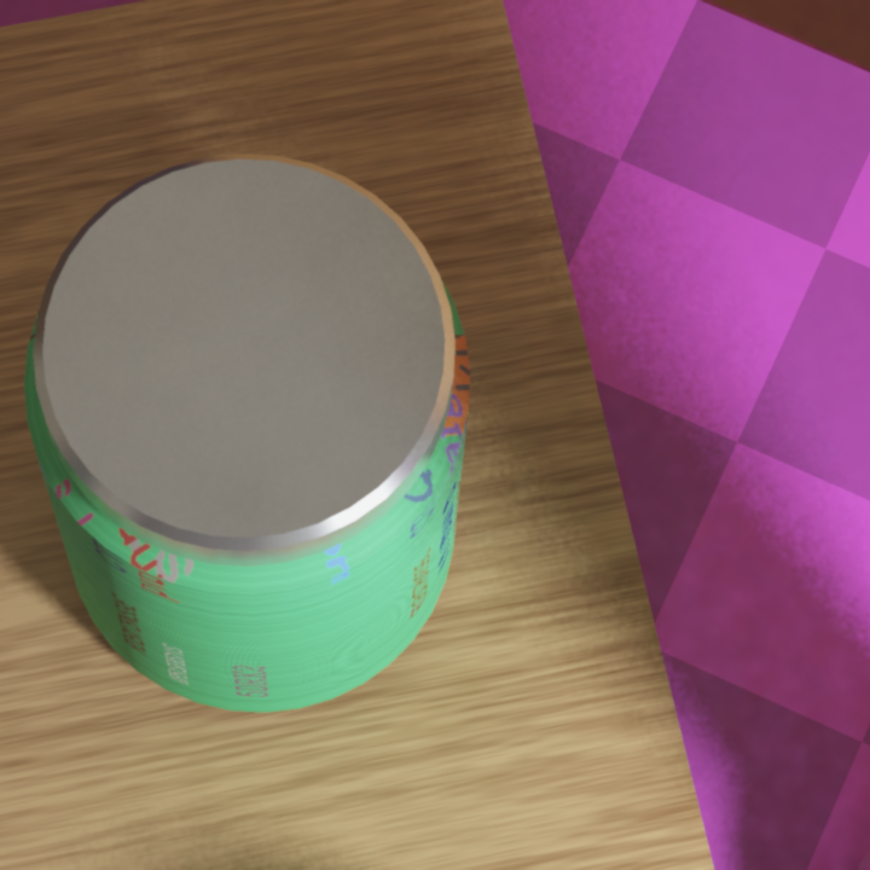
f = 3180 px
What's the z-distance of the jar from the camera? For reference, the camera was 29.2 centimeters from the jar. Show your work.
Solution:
Distance = 29.2 cm (as stated)
No estimate is needed, so the answer is 29.2 cm.
